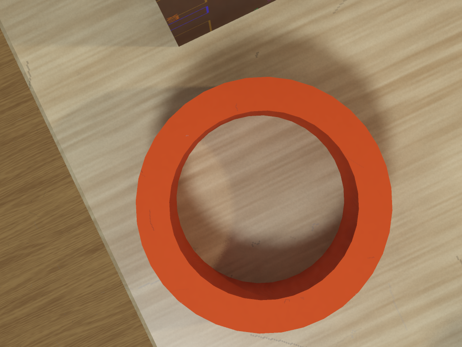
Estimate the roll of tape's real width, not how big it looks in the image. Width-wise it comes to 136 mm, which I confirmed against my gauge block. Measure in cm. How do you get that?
Physical size ≈ 13.6 cm, as given
Answer: 13.6 cm
